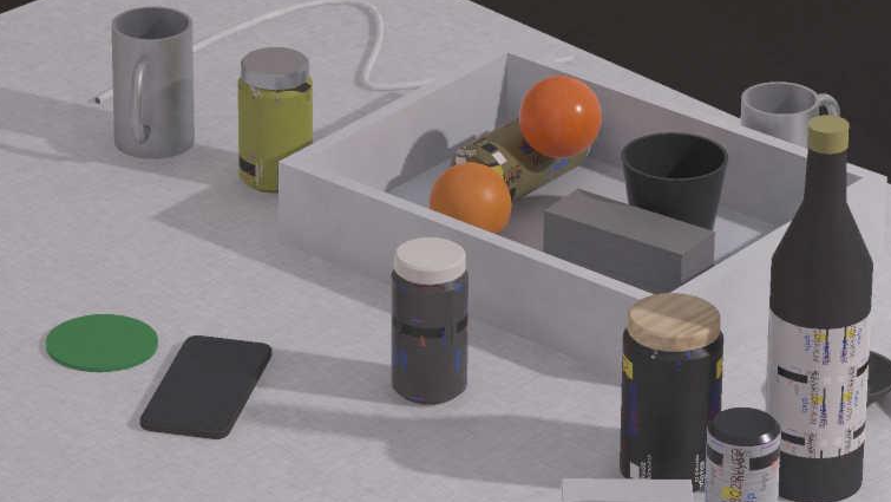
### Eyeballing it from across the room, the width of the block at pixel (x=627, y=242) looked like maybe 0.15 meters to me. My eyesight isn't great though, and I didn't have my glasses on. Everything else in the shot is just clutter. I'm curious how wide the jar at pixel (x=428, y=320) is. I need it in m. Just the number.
0.06

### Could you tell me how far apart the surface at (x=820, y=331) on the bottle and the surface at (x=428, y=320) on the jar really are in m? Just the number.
0.33

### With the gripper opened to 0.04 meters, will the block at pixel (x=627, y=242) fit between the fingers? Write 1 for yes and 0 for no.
0

